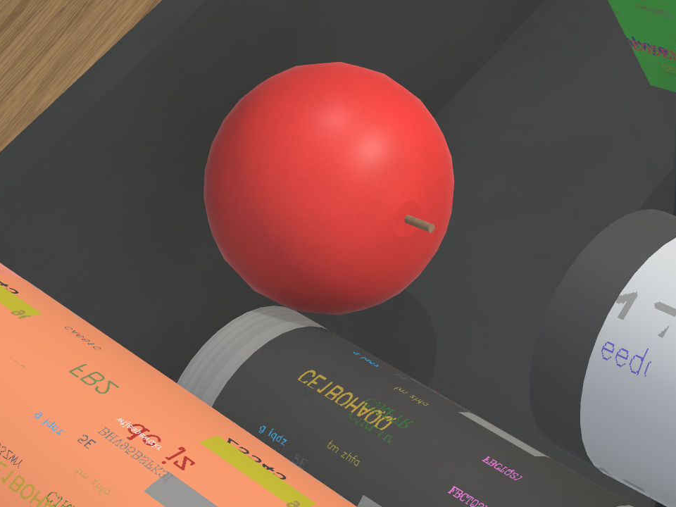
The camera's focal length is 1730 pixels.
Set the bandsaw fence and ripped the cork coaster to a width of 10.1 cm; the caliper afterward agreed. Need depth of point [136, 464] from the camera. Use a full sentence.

The distance from the camera to point [136, 464] is 34 cm.

